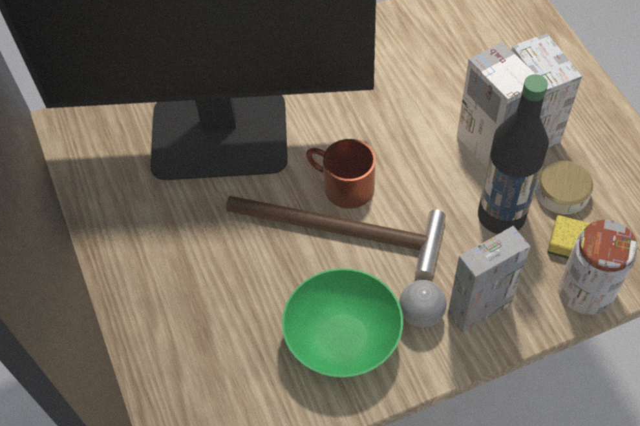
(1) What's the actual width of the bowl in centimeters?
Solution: 16.2 centimeters
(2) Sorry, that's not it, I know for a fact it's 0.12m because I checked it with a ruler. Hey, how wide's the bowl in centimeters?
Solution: 12 centimeters
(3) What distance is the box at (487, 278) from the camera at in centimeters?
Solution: 83.8 centimeters
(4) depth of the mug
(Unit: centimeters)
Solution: 102.8 centimeters
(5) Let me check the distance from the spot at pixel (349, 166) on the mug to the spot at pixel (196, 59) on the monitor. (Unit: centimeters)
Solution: 21.7 centimeters
